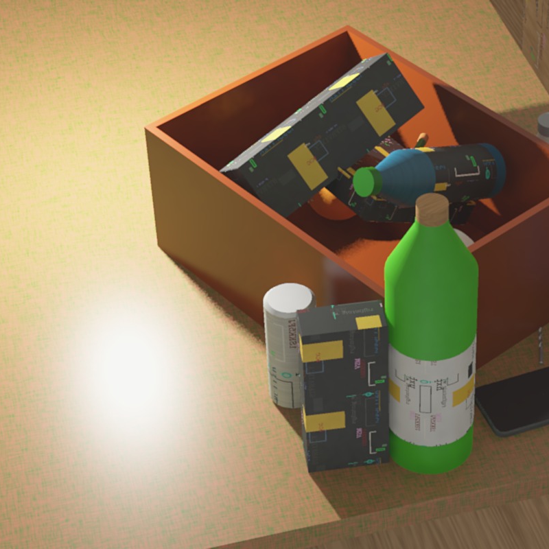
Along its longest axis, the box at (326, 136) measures 0.2 m.
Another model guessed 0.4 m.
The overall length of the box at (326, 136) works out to 0.2 m.
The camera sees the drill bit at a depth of 2 m.
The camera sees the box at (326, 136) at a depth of 2 m.
